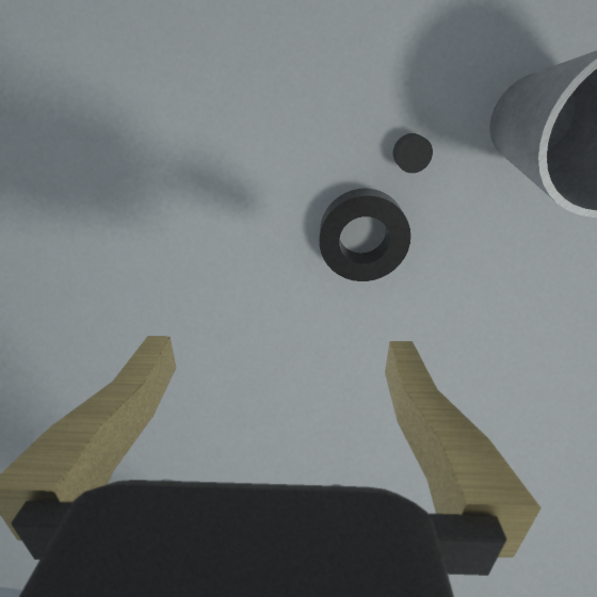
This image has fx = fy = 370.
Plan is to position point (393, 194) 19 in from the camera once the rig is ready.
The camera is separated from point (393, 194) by 9.5 in.
